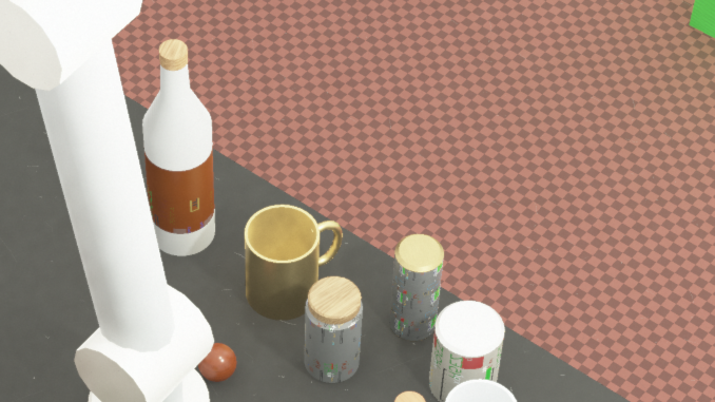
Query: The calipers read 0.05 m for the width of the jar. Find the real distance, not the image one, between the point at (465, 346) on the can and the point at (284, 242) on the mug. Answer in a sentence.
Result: Taking depth into account, the point at (465, 346) on the can and the point at (284, 242) on the mug are 0.23 m apart.
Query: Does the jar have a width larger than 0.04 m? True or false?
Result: true
